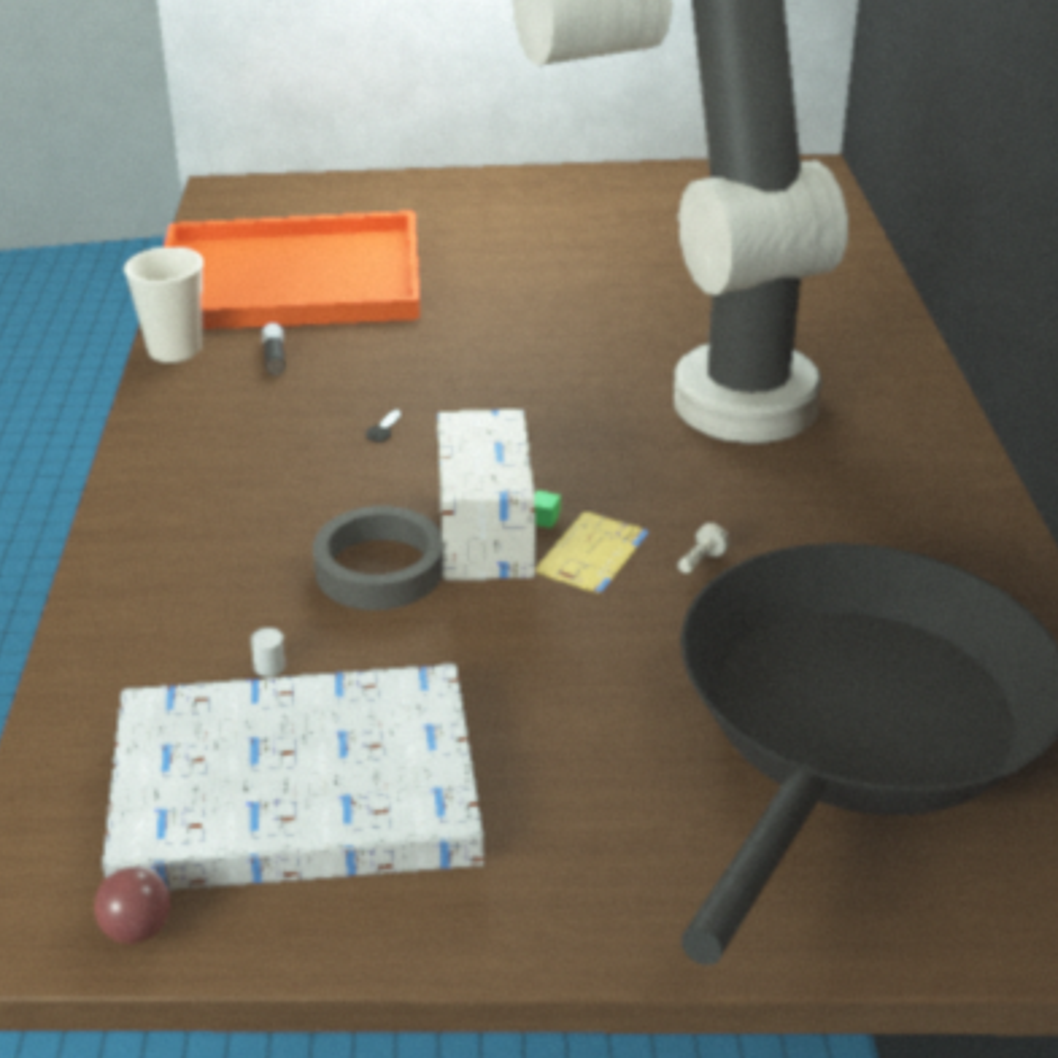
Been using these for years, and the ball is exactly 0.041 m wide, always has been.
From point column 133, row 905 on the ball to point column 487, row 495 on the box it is 0.405 m.
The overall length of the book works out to 0.224 m.
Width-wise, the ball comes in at 0.041 m.
